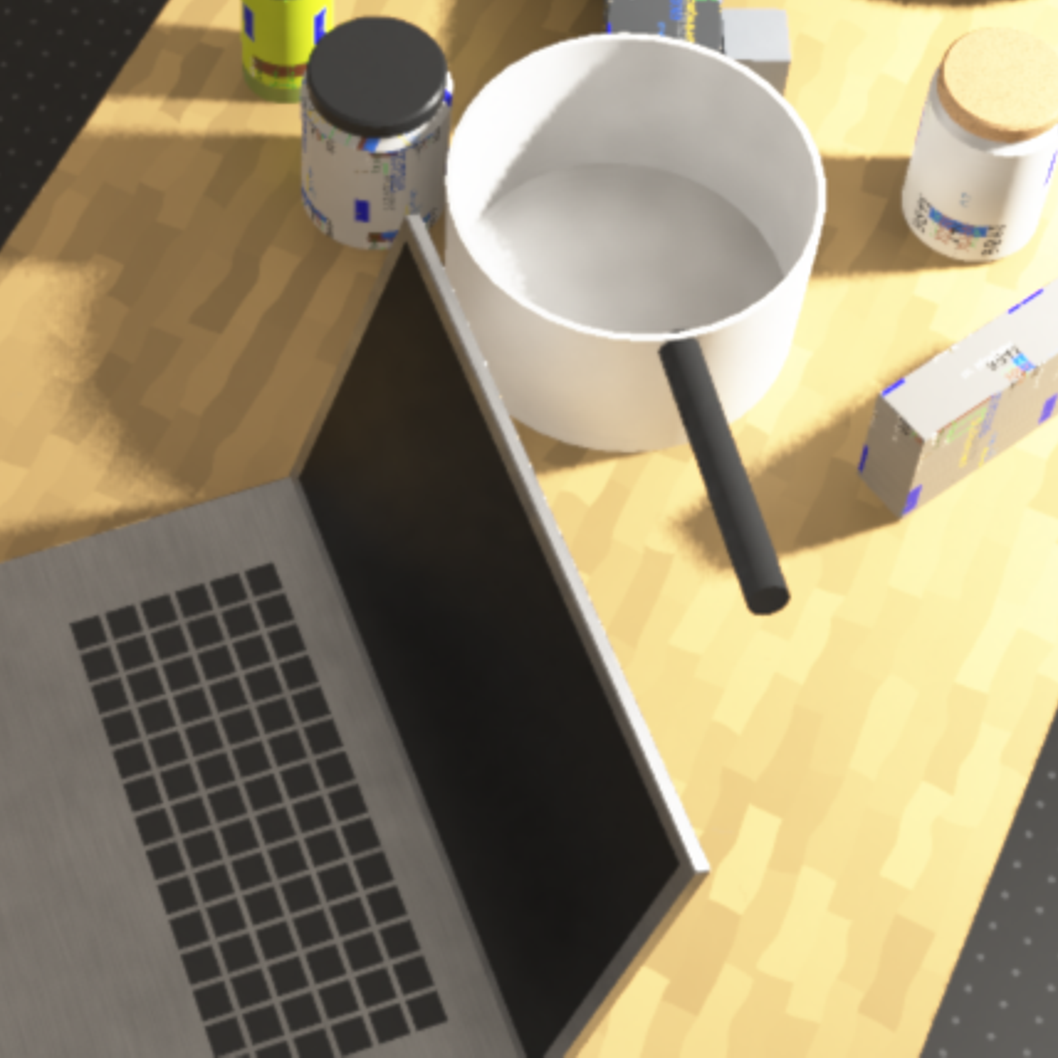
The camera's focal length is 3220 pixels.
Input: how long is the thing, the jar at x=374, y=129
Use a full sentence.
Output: The longest visible dimension of the jar at x=374, y=129 is 0.13 meters.
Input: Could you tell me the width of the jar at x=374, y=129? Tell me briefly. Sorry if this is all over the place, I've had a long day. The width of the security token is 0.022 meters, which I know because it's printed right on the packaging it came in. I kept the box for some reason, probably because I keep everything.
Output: The jar at x=374, y=129 measures 0.08 meters across.
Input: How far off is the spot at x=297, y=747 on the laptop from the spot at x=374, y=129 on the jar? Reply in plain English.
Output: Straight-line distance, the spot at x=374, y=129 on the jar to the spot at x=297, y=747 on the laptop: 0.33 meters.
